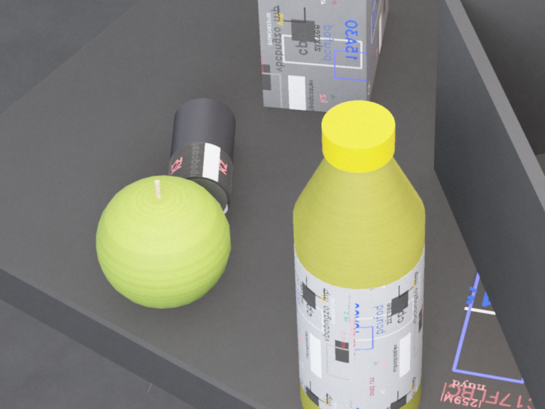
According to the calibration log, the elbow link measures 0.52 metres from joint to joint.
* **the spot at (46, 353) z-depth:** 2.012 metres.
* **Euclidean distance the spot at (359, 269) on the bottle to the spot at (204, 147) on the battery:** 0.2 metres.
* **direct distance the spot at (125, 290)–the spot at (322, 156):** 0.155 metres.
